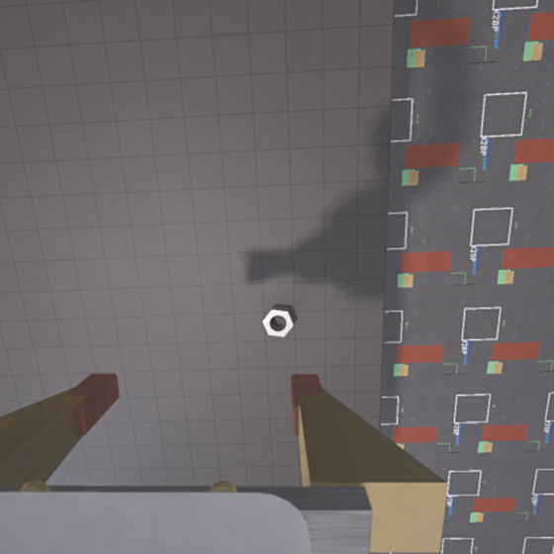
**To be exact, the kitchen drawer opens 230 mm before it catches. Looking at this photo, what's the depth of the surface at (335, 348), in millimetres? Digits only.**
230

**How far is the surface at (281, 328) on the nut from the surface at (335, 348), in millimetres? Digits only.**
46

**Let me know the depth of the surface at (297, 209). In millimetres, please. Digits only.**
209

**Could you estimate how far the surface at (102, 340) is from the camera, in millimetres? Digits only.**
233

